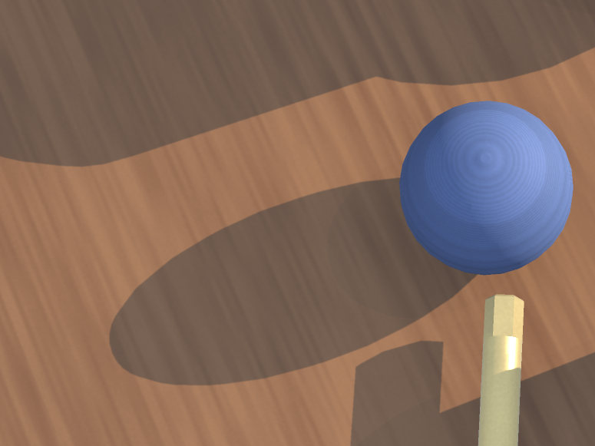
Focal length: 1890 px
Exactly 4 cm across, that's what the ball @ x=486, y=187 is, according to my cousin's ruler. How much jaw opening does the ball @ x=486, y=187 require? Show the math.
Actual size = 4.0 cm (from the question)
There's nothing to calculate: the width is 4.0 cm.
